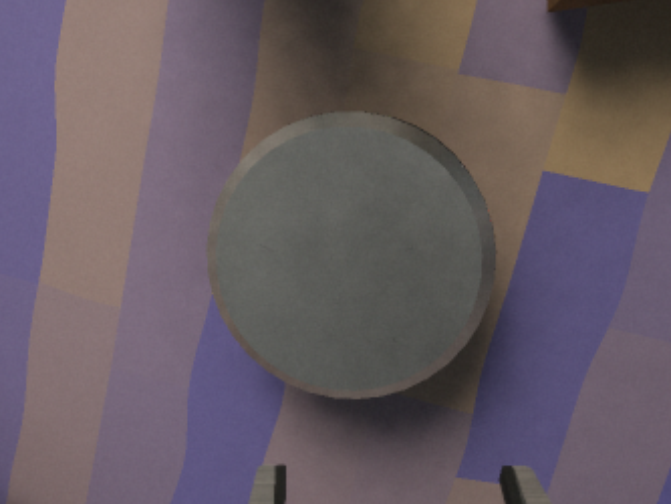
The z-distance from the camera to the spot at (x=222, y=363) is 10.7 inches.
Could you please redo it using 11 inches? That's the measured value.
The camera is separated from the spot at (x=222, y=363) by 11 inches.
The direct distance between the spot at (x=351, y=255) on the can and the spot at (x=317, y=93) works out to 2.4 inches.
